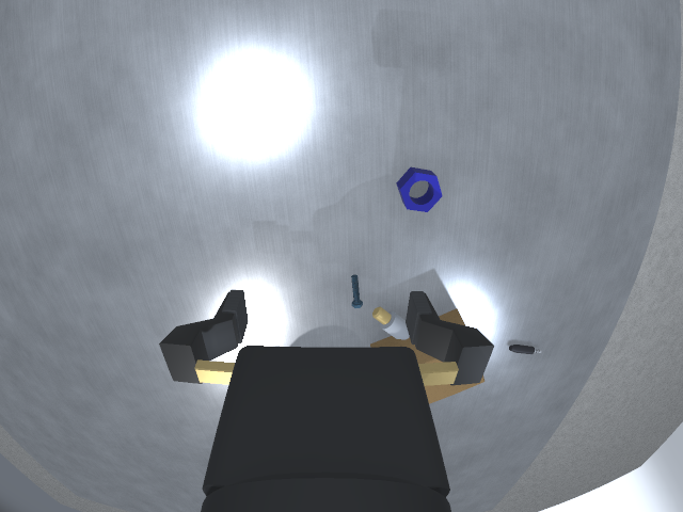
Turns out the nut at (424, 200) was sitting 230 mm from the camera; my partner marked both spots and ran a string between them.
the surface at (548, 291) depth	286 mm
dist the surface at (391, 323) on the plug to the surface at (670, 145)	325 mm
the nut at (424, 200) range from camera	230 mm
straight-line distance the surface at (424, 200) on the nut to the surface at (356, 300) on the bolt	94 mm
